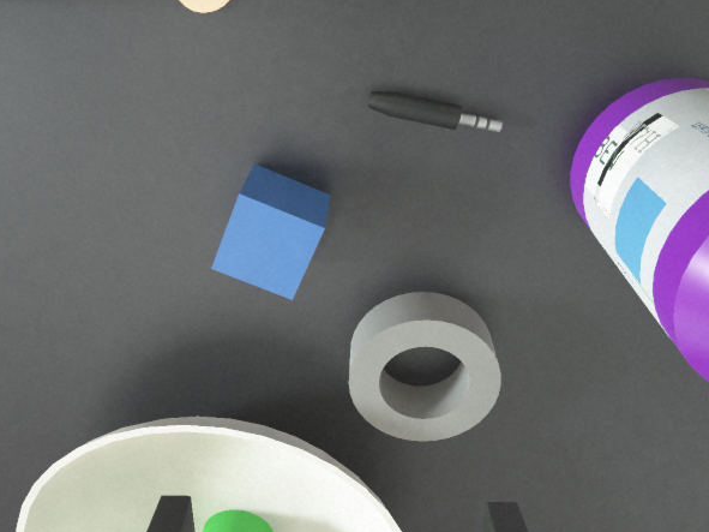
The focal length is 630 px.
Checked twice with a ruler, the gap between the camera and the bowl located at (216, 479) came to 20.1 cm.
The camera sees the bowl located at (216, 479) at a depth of 20.1 cm.
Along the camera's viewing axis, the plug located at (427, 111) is 14.3 cm out.
